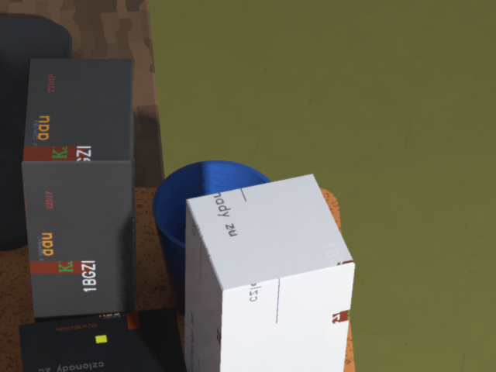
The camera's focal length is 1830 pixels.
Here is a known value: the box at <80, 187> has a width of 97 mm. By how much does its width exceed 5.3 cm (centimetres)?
4.4 cm

